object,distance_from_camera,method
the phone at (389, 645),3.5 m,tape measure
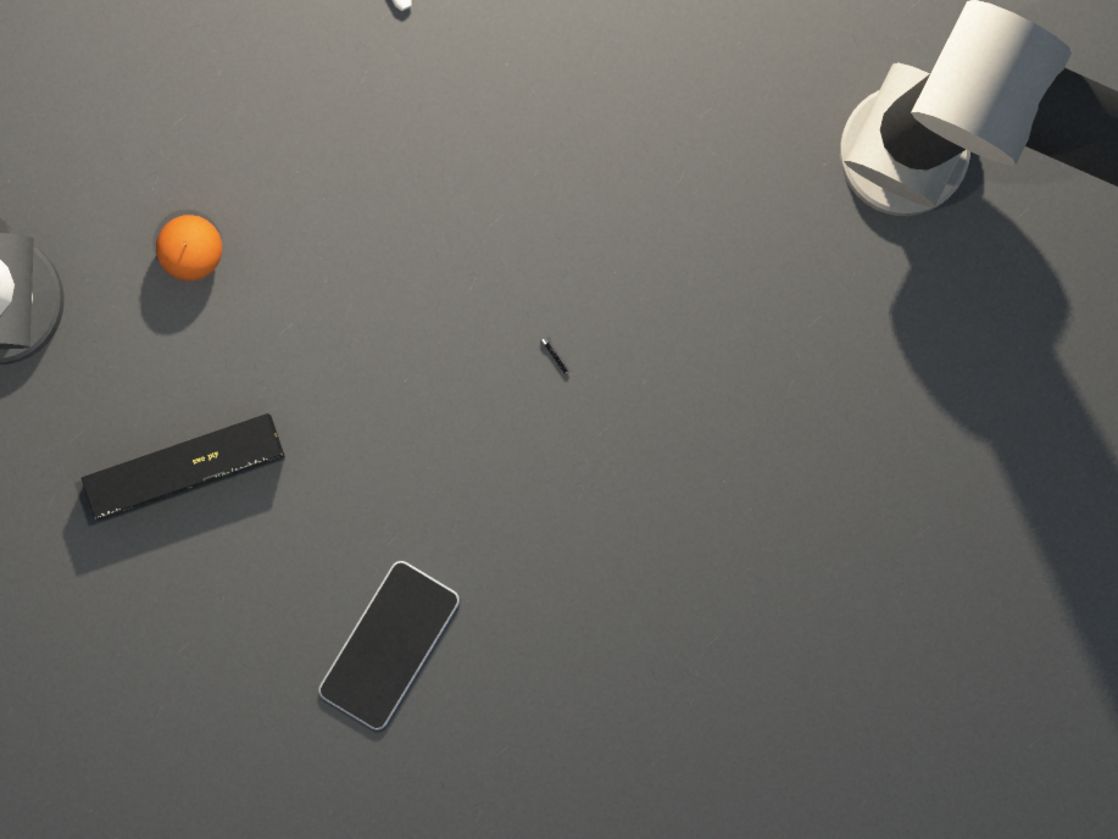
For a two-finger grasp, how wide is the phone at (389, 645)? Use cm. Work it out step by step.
Depth = 350.0 cm (as stated)
Endpoints: (356, 626), (421, 665)
Span in the image = sqrt((421 - 356)^2 + (665 - 626)^2) = 76 px
Focal length ≈ 3910 px
True span = depth * span in the image / focal length = 350.0 * 76 / 3910 = 6.8 cm
